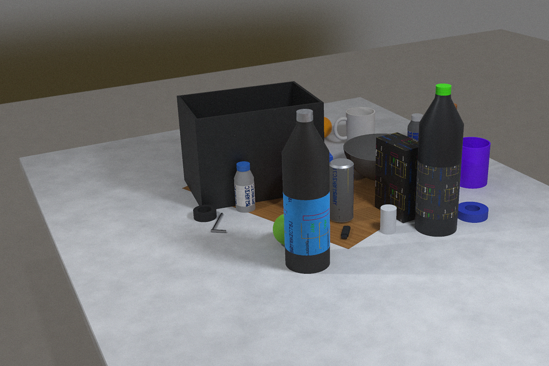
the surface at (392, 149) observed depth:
1.6 meters
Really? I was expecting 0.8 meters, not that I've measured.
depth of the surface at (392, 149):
1.6 meters
